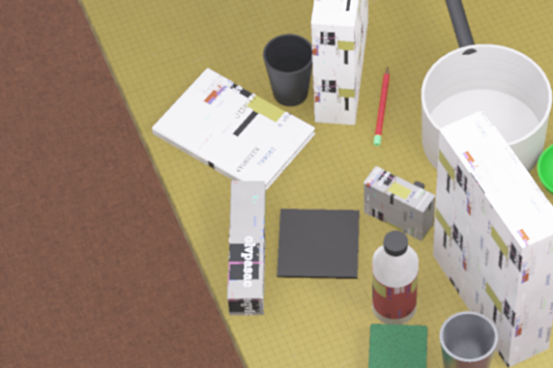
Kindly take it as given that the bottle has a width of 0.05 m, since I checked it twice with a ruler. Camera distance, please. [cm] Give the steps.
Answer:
Actual span ≈ 5.0 cm, as given
Edges: (372, 277), (417, 277)
Span in the image = 417 - 372 = 45 px
Focal length ≈ 1970 px
Depth = focal length · actual span / span in the image = 1970 · 5.0 / 45 = 218.9 cm
